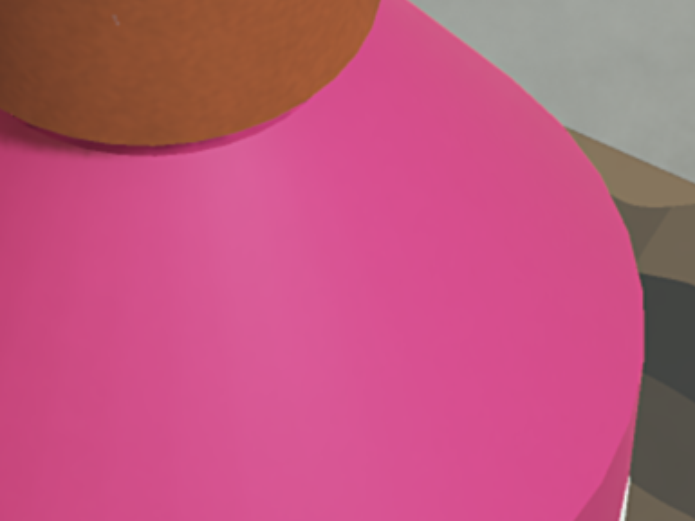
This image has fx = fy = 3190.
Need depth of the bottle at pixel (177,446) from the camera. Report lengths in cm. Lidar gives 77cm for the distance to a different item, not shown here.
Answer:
about 20.7 cm
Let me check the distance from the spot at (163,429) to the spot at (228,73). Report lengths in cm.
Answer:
about 2.6 cm
